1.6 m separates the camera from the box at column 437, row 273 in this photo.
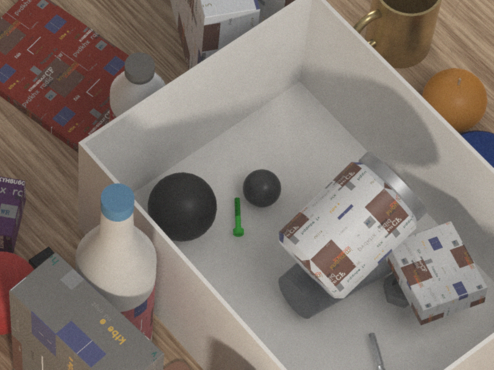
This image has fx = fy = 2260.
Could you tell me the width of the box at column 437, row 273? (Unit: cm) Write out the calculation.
Depth = 160.0 cm (given)
Opposite edges: (403, 291), (470, 256)
Size in the image = √((470 − 403)² + (291 − 256)²) = 76 px
True size = depth × size in the image ÷ focal length = 160.0 × 76 ÷ 2260 = 5.4 cm
